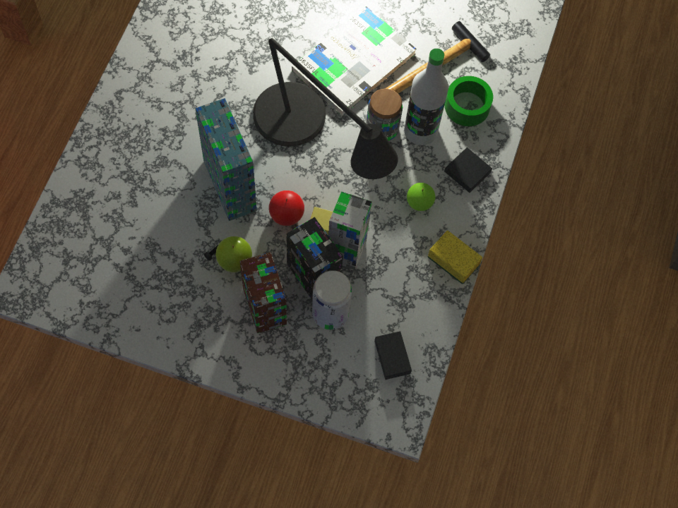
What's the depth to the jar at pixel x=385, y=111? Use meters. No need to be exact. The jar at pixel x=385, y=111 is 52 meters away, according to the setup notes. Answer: That 52 meters doesn't fit this picture. I'd estimate 2.3 meters.
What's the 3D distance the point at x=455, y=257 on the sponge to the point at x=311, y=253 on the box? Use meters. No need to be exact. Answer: 0.3 meters
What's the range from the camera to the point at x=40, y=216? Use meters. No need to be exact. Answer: 2.3 meters
